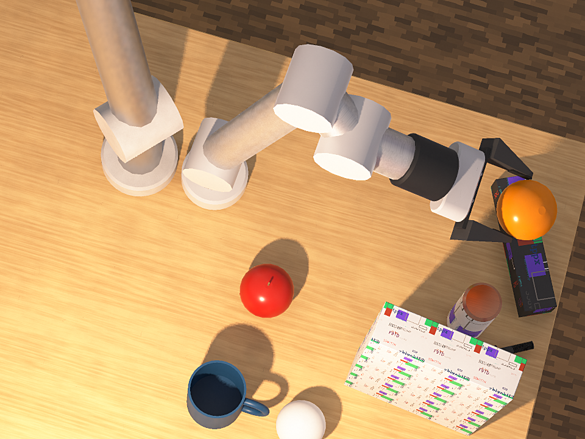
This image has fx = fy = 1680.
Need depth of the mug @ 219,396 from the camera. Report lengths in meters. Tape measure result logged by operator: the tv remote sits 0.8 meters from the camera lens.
2.28
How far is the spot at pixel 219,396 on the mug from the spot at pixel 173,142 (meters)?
0.36
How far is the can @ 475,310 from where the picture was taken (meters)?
2.21
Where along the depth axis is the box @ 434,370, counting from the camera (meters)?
2.03
